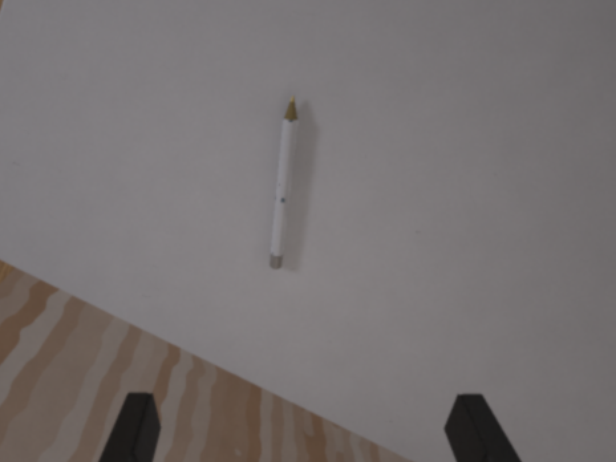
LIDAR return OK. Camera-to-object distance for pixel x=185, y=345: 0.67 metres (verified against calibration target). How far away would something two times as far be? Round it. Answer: 1.34 metres
